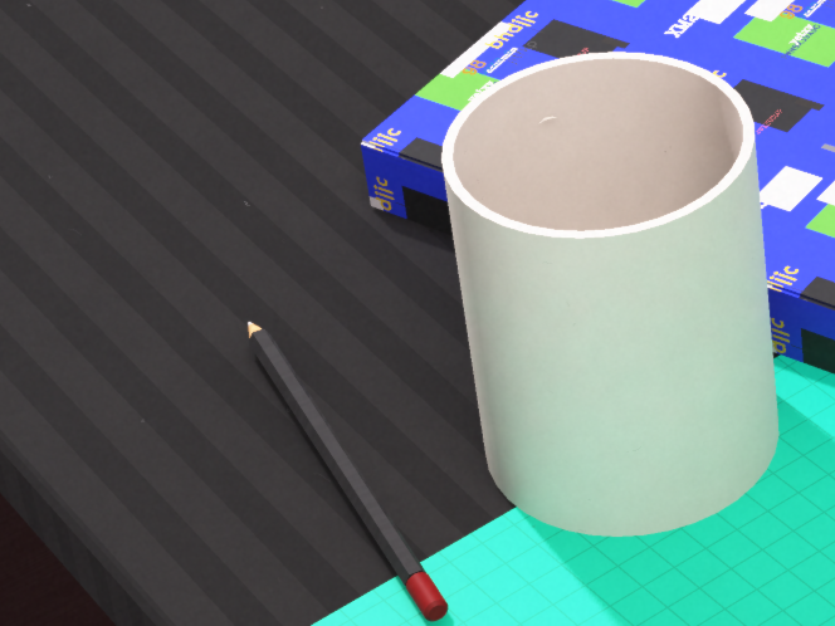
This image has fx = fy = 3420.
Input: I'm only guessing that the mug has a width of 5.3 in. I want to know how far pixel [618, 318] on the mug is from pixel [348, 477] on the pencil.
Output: 4.5 in
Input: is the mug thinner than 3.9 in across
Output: Yes
